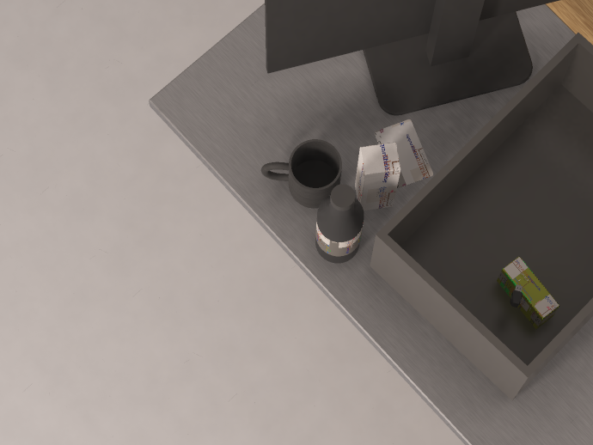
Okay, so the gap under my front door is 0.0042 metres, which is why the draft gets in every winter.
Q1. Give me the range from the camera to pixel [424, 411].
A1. Pixel [424, 411] sits about 3.2 metres away.

